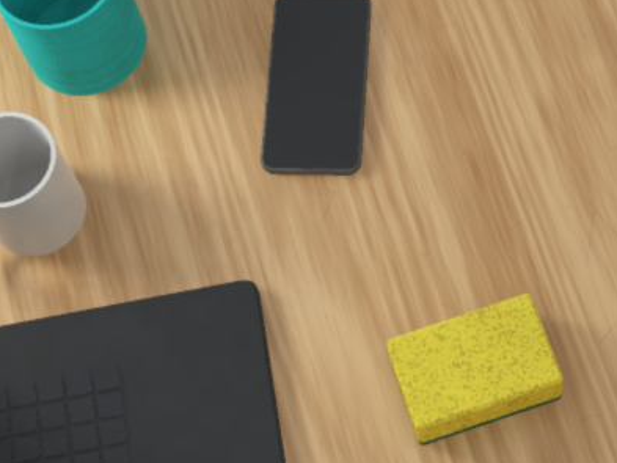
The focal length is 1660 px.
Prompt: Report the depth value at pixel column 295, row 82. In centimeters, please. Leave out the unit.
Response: 118.5

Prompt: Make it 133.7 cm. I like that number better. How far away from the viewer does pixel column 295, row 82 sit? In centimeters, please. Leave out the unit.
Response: 118.5

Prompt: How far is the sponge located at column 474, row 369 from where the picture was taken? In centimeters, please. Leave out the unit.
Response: 105

